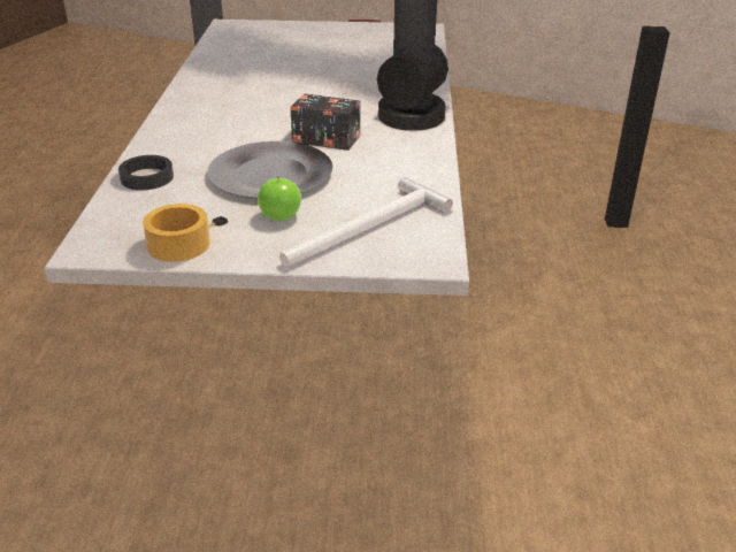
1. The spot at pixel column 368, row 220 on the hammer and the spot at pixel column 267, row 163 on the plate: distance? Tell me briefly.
About 0.31 metres.
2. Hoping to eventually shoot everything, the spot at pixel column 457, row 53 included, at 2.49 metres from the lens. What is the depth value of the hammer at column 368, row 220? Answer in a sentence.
The camera is 1.34 metres from the hammer at column 368, row 220.
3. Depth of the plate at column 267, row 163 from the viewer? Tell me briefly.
About 1.54 metres from the camera.
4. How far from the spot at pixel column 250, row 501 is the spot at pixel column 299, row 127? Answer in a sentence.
They're about 0.93 metres apart.
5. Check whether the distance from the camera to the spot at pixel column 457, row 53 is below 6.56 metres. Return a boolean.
True
